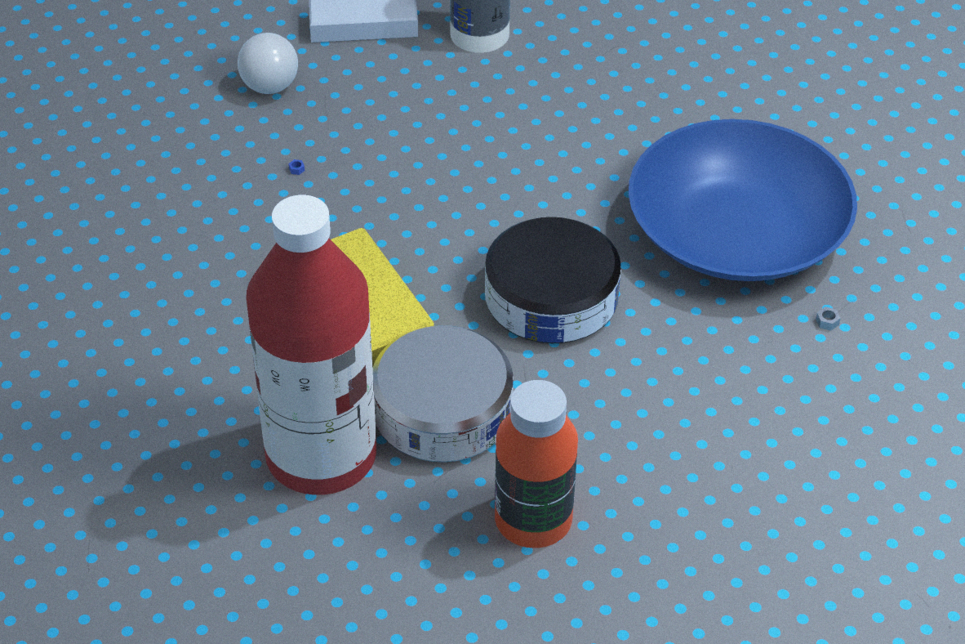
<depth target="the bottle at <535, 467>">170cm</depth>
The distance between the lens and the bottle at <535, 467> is 170cm.
